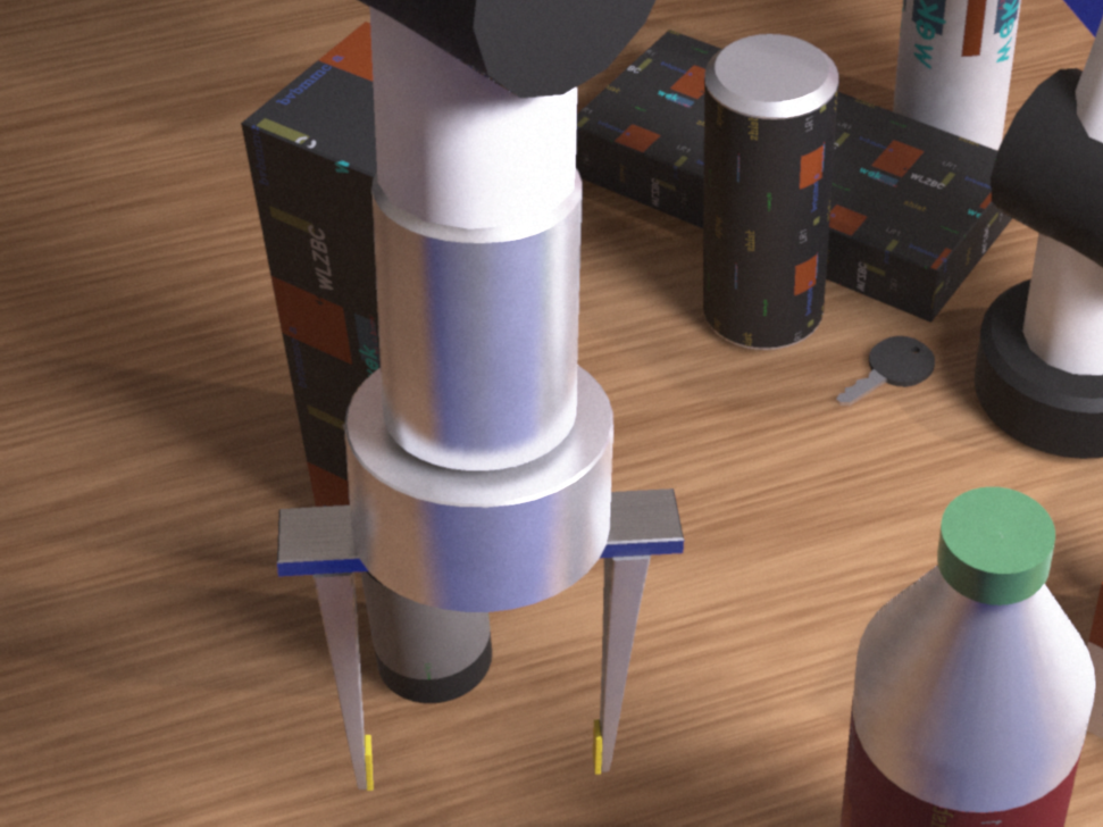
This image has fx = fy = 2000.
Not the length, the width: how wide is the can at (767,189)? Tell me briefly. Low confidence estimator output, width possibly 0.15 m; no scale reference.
The width of the can at (767,189) is 0.052 m.
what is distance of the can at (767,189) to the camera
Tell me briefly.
The can at (767,189) has a depth from the camera of 0.798 m.
